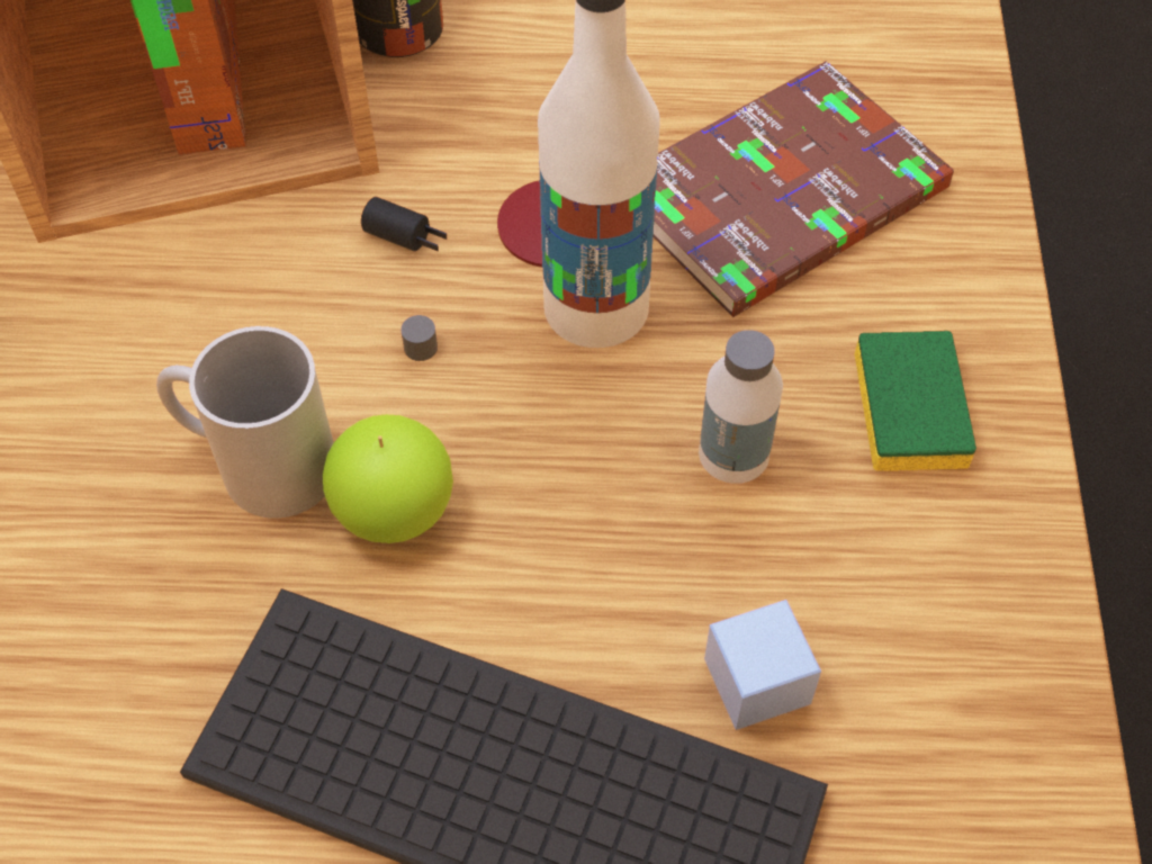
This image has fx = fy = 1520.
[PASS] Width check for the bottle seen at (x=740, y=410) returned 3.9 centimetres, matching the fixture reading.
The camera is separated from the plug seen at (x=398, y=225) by 92.9 centimetres.
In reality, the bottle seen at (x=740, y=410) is 3.9 centimetres wide.
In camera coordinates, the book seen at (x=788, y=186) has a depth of 95.3 centimetres.
